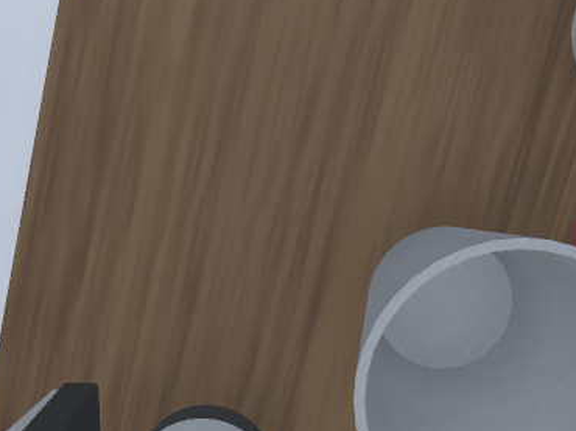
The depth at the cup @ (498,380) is 11.6 in.
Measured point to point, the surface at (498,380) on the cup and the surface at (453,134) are 3.8 in apart.
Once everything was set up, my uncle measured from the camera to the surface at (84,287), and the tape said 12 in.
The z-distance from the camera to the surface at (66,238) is 11.9 in.
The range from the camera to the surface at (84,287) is 12 in.
